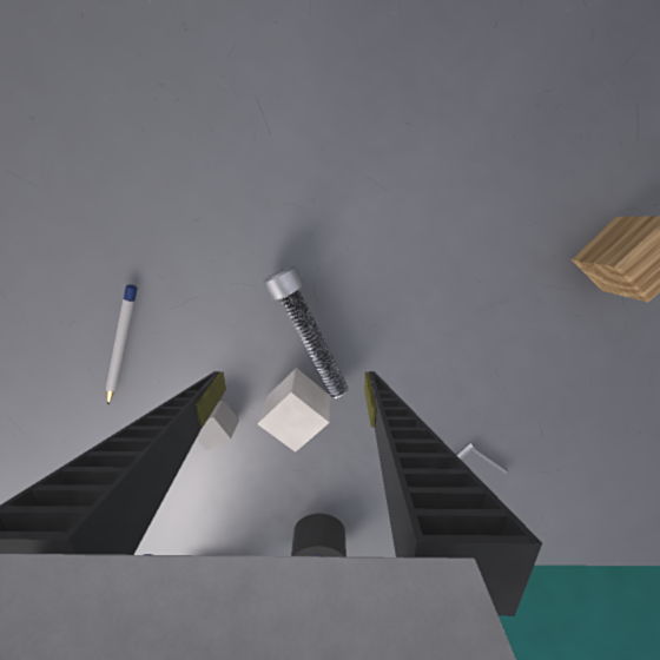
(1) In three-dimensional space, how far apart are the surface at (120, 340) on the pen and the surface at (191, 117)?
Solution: 16 centimetres
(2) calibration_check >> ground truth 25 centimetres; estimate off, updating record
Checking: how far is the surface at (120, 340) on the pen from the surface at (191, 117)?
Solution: 25 centimetres
